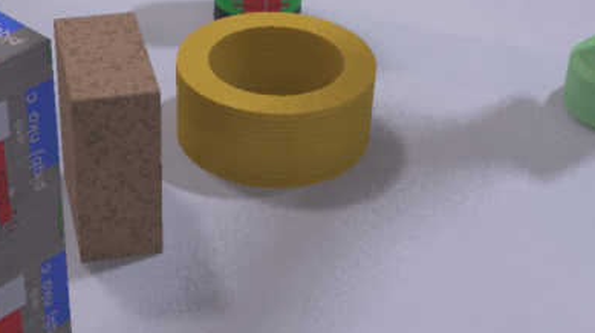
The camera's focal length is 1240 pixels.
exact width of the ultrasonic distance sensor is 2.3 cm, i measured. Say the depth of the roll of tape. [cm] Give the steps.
Physical size ≈ 10.7 cm
Opposite edges: (176, 100), (372, 100)
Size in pixels = 372 − 176 = 196 px
Depth = focal length × physical size / size in pixels = 1240 × 10.7 / 196 = 67.7 cm
